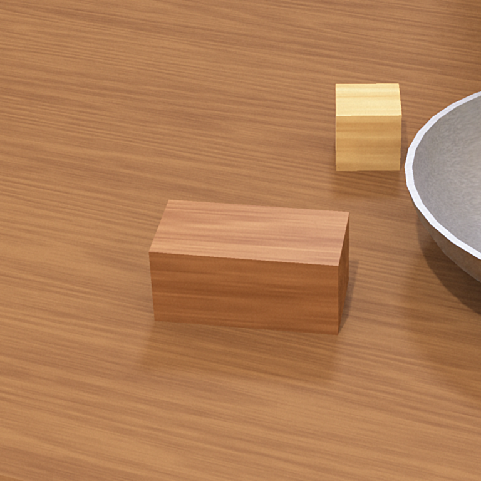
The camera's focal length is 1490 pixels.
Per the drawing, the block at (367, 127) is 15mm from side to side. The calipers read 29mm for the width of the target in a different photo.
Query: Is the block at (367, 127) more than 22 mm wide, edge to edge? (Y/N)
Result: N
